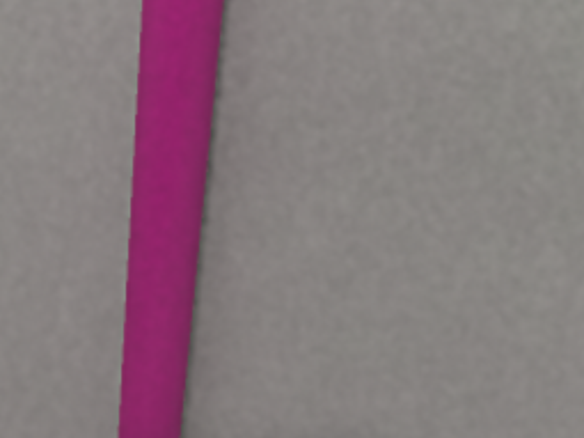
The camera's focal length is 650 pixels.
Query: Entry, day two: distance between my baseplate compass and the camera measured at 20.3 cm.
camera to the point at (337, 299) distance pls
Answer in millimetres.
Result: The z-distance from the camera to the point at (337, 299) is 106 mm.
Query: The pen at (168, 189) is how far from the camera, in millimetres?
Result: Along the camera's viewing axis, the pen at (168, 189) is 94 mm out.
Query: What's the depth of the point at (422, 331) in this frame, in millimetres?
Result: The camera sees the point at (422, 331) at a depth of 104 mm.
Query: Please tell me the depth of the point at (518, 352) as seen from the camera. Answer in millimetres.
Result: The distance between the lens and the point at (518, 352) is 100 mm.
